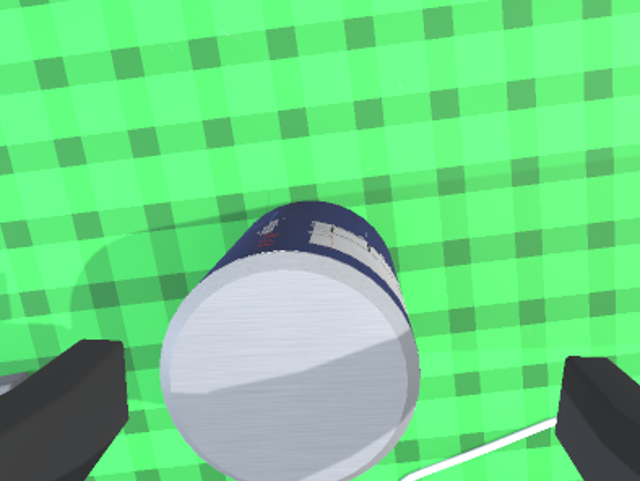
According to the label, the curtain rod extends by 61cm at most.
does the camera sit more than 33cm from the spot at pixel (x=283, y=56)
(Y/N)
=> N.
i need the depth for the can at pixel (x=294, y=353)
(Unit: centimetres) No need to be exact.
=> 16cm.
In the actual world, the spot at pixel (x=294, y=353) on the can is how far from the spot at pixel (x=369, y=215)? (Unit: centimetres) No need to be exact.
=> 11cm.
